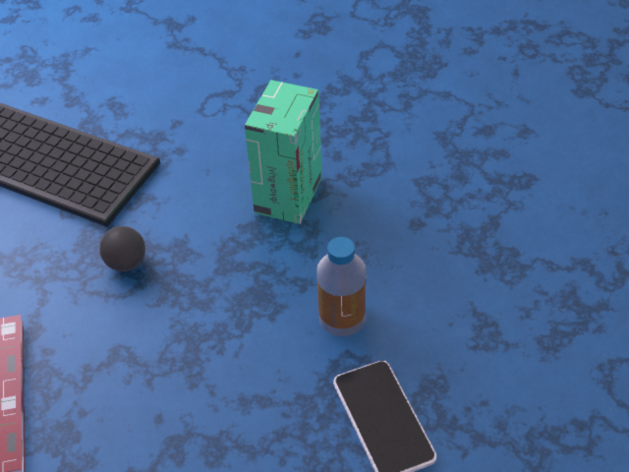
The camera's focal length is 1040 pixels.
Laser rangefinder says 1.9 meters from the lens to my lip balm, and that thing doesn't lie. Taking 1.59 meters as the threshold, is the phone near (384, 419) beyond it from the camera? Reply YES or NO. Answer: NO
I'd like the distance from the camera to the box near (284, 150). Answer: 1.26 meters
